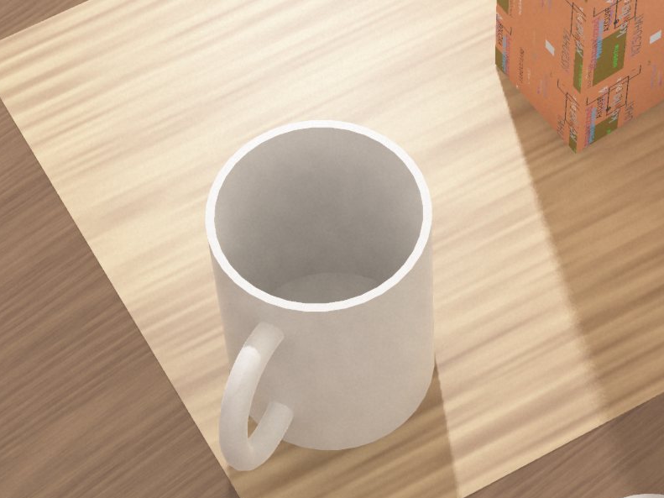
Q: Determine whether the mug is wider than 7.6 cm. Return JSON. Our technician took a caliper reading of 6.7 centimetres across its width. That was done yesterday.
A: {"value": false}
